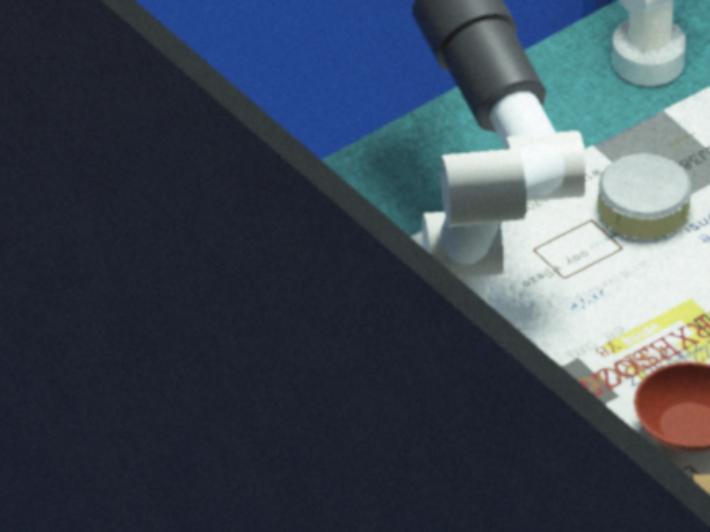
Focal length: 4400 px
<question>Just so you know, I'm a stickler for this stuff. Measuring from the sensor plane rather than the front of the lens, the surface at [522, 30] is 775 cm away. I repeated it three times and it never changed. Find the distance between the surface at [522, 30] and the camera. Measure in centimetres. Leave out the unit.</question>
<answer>775</answer>
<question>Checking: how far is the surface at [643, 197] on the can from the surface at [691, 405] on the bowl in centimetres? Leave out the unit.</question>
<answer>32</answer>
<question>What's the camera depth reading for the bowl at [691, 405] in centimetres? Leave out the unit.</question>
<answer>528</answer>
